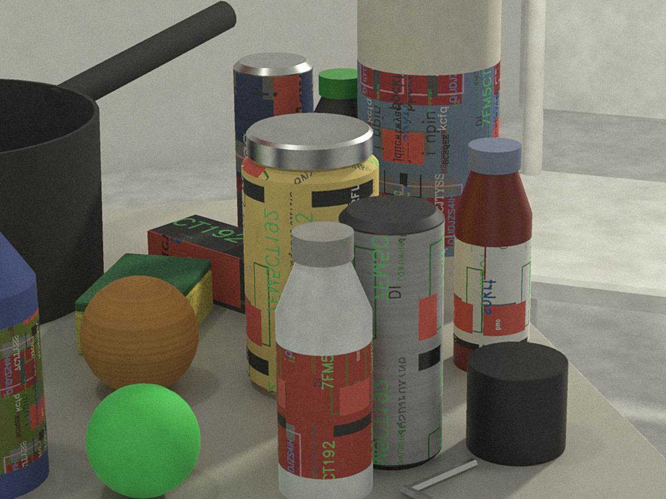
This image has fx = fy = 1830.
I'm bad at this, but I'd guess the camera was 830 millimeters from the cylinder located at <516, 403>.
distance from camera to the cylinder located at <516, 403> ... 930 millimeters
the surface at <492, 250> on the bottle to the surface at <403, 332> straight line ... 135 millimeters
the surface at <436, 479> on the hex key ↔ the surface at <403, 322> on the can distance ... 82 millimeters
